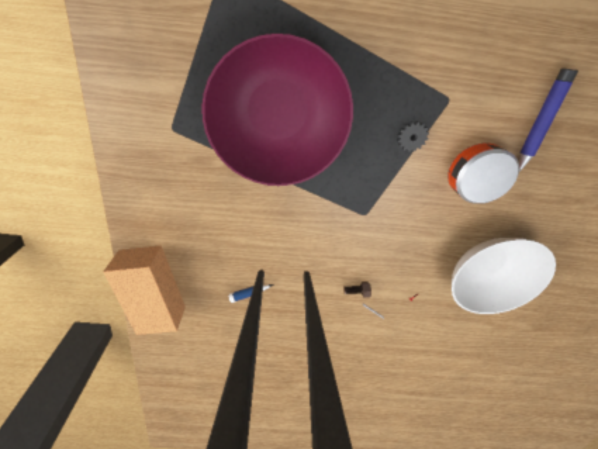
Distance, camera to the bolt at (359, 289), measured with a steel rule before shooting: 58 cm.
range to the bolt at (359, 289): 58 cm
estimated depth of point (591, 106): 43.2 cm
